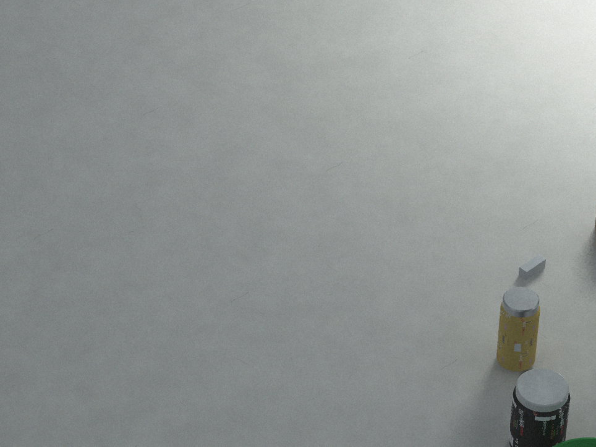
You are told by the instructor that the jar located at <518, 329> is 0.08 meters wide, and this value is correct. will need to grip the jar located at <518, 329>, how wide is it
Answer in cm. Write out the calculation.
Physical size ≈ 8.0 cm (as stated)
Answer: 8.0 cm
